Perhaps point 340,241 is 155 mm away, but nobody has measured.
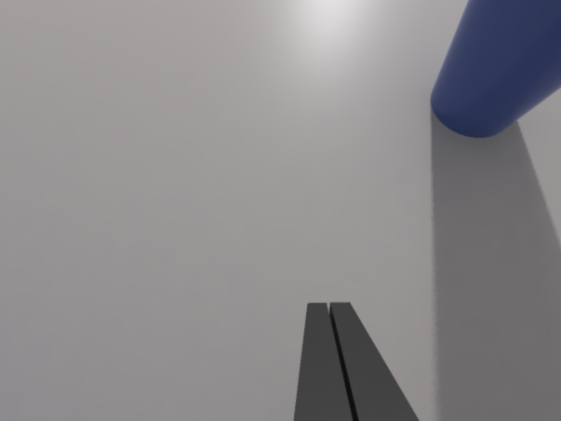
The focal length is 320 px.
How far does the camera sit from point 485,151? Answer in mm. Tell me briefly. Around 216 mm.
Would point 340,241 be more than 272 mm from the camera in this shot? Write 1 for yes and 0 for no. 0
